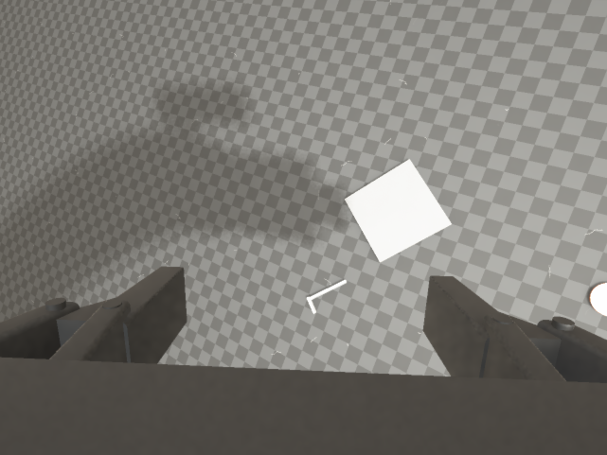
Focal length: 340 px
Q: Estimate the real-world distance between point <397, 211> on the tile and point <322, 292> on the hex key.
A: approximately 9 centimeters
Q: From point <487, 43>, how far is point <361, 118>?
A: approximately 10 centimeters
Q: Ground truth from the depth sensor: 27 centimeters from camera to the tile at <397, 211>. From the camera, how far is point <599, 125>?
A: approximately 23 centimeters
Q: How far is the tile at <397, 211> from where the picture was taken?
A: 27 centimeters
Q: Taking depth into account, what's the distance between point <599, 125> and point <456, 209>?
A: approximately 10 centimeters
